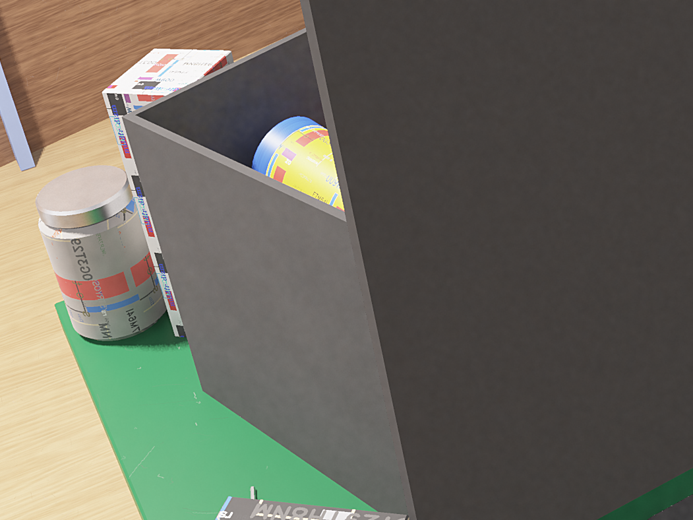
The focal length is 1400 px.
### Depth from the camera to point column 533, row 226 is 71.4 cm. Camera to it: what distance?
Using the given value, 71.4 cm.

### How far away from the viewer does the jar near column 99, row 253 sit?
That's 133.1 cm.

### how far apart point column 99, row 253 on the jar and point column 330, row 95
74.2 cm

